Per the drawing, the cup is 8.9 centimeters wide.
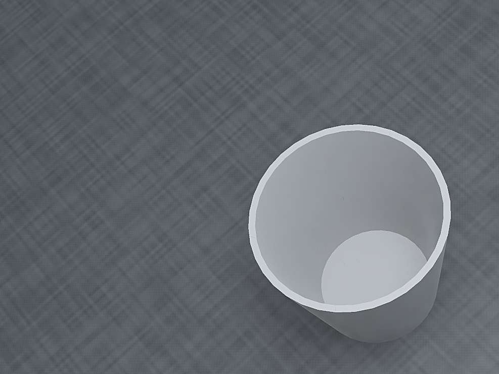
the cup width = 8.9 centimeters.
